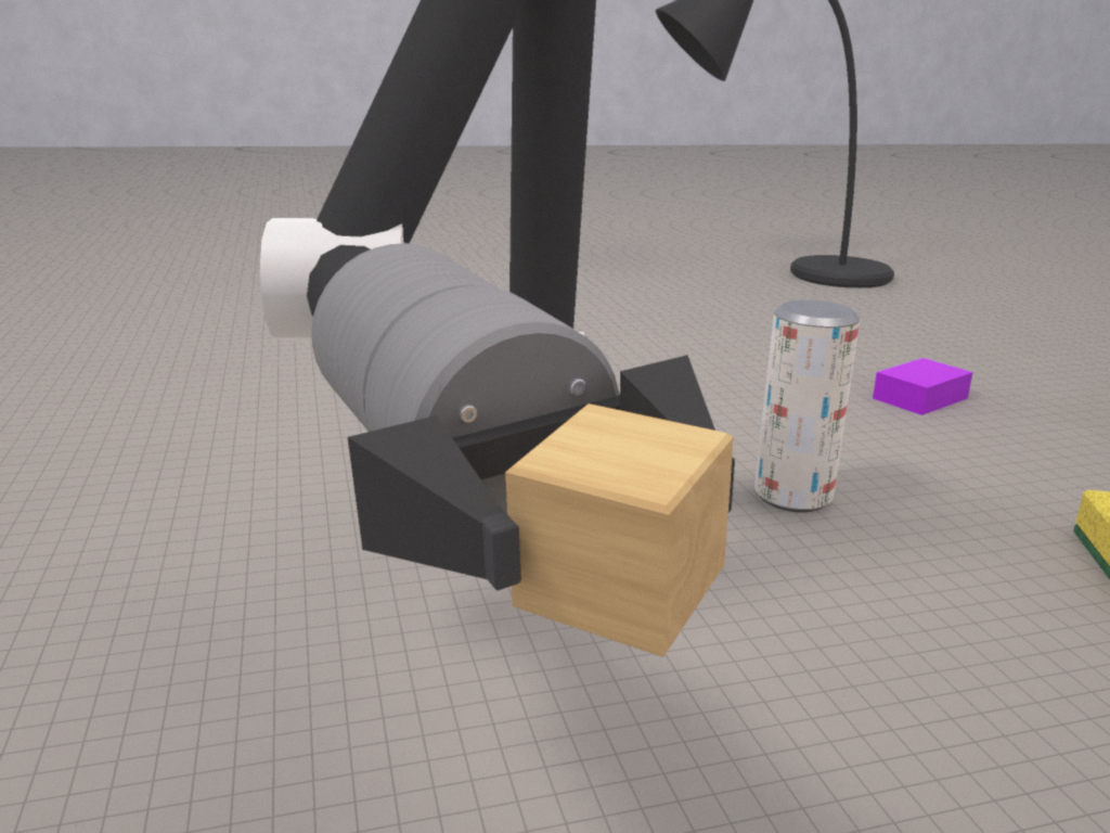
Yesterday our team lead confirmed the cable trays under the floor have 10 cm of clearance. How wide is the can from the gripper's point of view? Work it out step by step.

Depth ≈ 59.3 cm
Opposite edges: (764, 401), (846, 411)
Apparent size = sqrt((846 - 764)^2 + (411 - 401)^2) = 83 px
Focal length ≈ 920 px
True size = depth * apparent size / focal length = 59.3 * 83 / 920 = 5.3 cm
